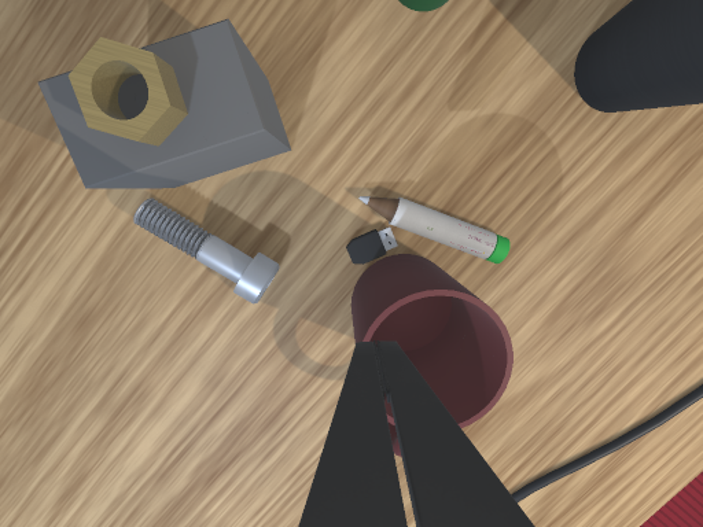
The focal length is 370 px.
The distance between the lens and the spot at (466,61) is 0.239m.
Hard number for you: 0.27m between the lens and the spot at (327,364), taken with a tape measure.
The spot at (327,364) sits 0.27m from the camera.
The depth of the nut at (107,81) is 0.141m.
